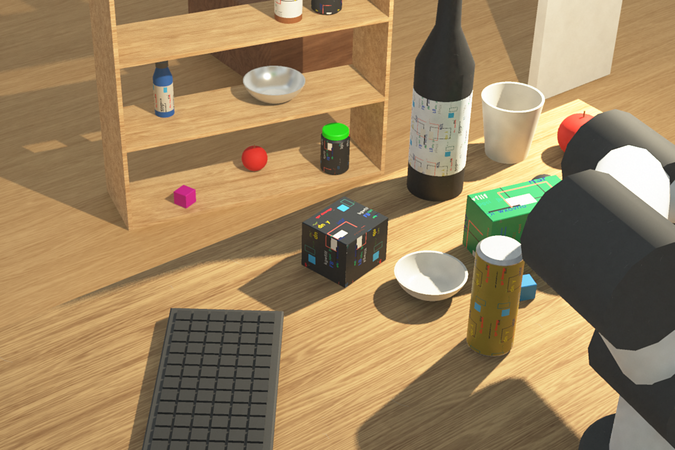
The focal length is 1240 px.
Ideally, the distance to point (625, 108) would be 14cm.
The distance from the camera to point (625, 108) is 346.6cm.
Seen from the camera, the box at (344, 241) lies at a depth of 145.5cm.
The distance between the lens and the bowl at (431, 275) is 150.4cm.
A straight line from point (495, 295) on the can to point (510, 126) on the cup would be 41.2cm long.
